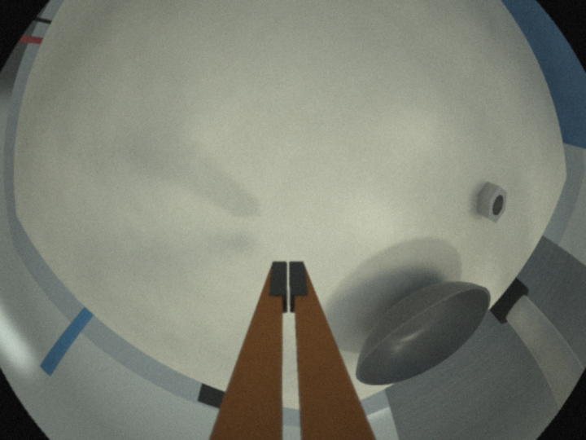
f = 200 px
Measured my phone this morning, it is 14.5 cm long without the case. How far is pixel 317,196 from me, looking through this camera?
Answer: approximately 13.3 cm
